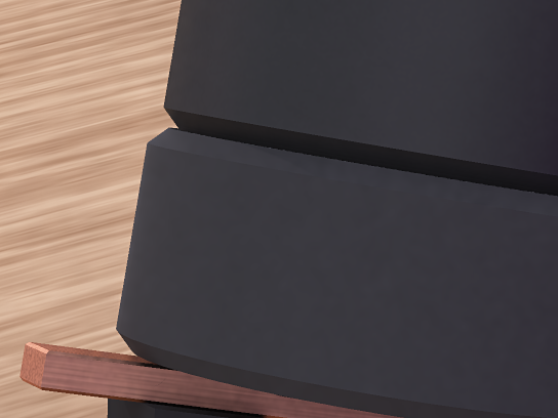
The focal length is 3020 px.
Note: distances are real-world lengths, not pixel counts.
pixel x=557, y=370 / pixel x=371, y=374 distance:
2.9 centimetres.
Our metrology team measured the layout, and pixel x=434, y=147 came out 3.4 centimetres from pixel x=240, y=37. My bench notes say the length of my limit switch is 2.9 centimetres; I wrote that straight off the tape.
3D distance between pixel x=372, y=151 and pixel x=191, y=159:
2.9 centimetres.
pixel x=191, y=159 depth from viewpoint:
44.6 centimetres.
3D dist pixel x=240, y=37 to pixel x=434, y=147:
3.4 centimetres.
